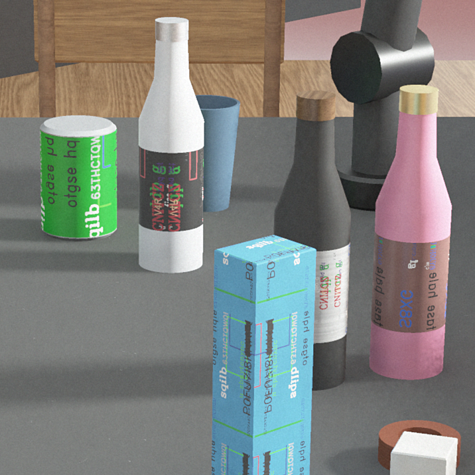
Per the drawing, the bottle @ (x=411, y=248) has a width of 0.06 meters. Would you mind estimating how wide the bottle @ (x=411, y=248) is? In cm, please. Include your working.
Actual size = 6.0 cm (given)
No estimate is needed, so the answer is 6.0 cm.
